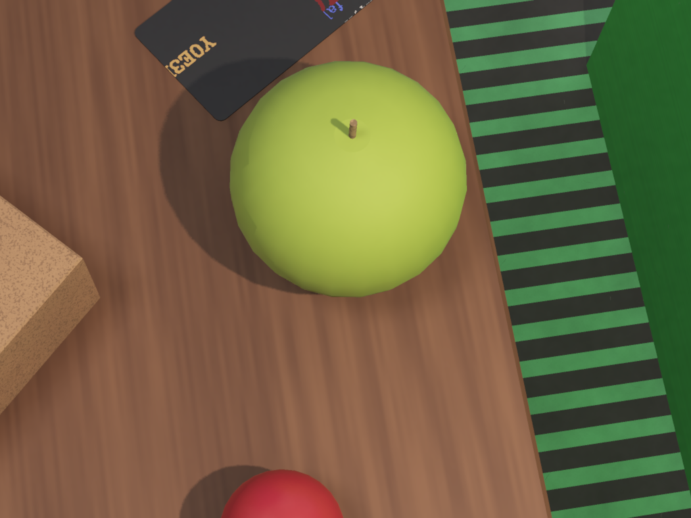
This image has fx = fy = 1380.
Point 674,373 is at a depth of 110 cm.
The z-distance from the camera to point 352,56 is 48 cm.
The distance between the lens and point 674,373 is 110 cm.
